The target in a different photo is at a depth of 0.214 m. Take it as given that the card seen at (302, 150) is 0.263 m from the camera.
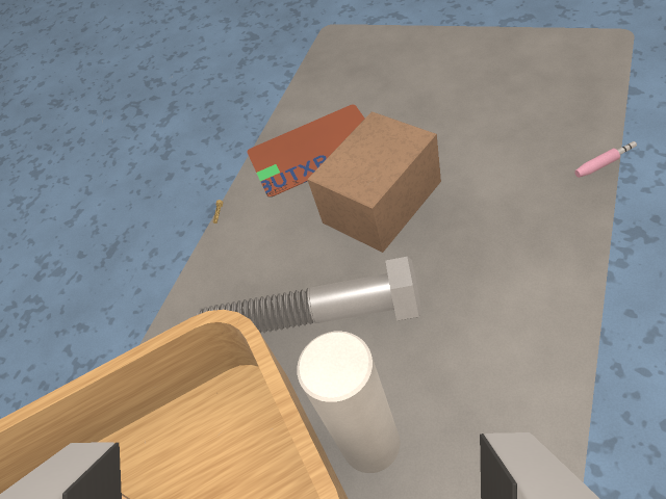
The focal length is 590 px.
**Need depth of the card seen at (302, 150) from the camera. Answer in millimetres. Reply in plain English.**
263mm.

